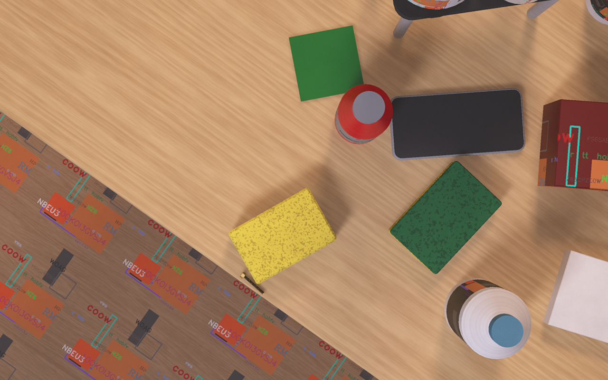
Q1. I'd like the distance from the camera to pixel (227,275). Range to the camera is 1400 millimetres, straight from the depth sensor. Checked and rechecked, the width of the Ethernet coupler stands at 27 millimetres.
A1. 1400 millimetres

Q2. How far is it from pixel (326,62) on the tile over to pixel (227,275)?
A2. roughly 677 millimetres

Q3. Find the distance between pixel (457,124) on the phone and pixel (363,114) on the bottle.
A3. roughly 150 millimetres

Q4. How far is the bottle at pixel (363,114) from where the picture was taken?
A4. roughly 670 millimetres

